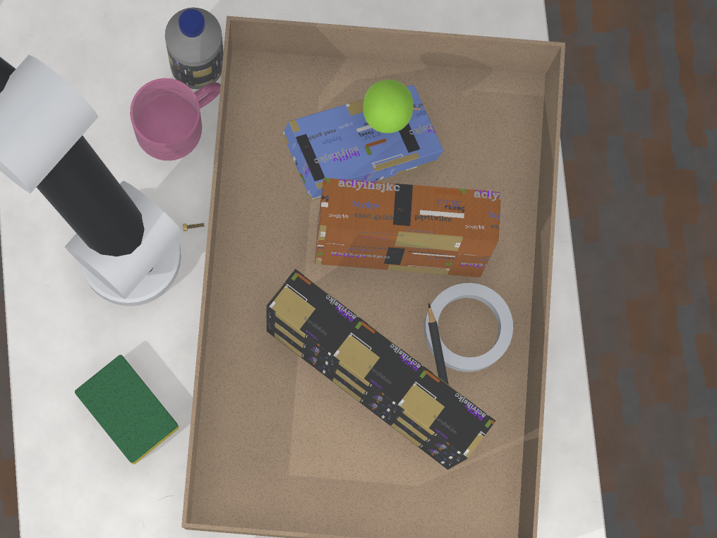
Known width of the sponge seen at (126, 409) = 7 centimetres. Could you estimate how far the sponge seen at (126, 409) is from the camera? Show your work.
Actual size = 7.0 cm, as given
Edge pixels: (103, 428), (150, 390)
Apparent size = sqrt((150 - 103)**2 + (428 - 390)**2) = 60 px
Focal length ~ 1750 px
Distance = focal length * actual size / apparent size = 1750 * 7.0 / 60 = 204.2 cm
